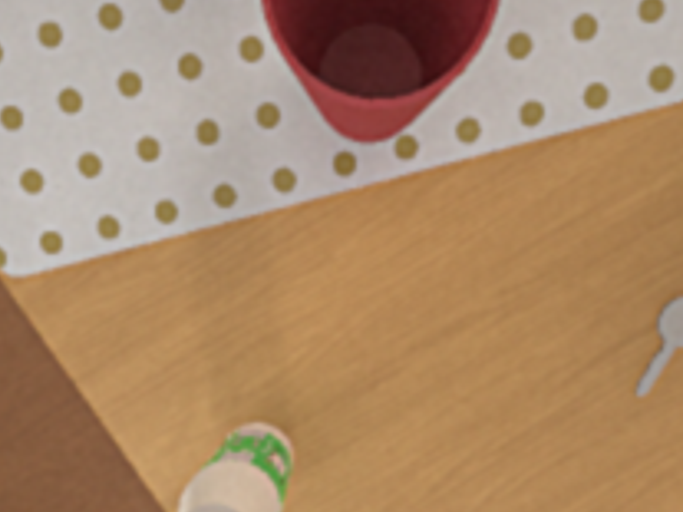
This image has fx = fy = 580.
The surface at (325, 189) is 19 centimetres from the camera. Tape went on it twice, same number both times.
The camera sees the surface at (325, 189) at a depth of 19 centimetres.
